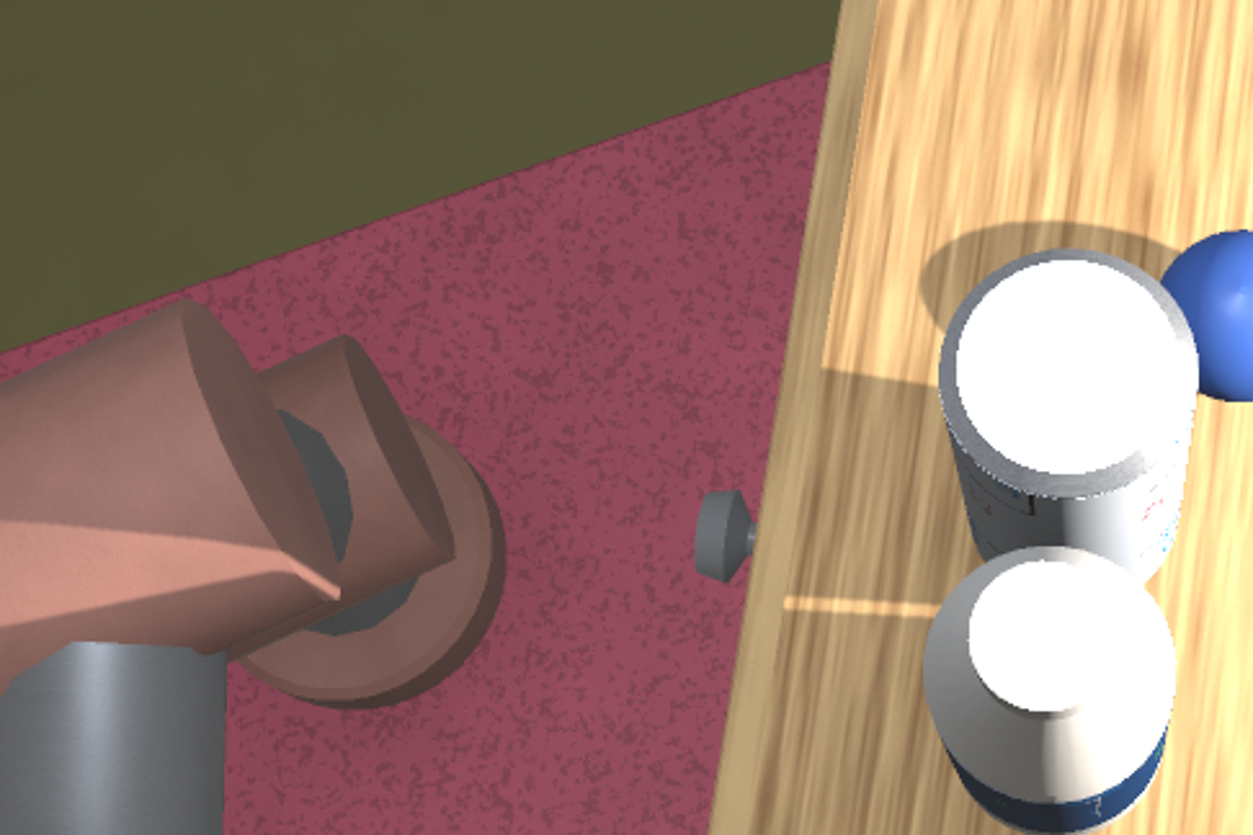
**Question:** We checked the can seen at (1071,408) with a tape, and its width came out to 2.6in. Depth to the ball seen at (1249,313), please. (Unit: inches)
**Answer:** 30.9in

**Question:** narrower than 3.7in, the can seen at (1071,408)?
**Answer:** yes

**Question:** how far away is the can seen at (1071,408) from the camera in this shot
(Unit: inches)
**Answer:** 26.1in

